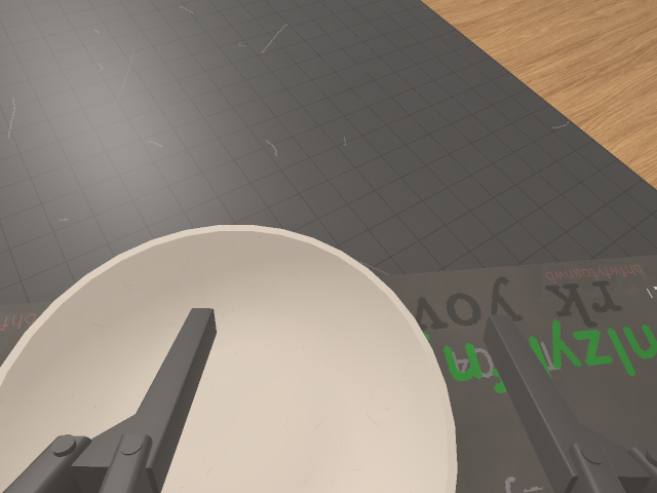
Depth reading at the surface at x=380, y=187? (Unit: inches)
9 inches
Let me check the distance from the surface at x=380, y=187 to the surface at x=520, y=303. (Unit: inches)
3.6 inches
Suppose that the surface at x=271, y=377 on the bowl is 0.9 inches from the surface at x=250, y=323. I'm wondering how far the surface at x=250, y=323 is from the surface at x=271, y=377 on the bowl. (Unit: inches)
0.9 inches
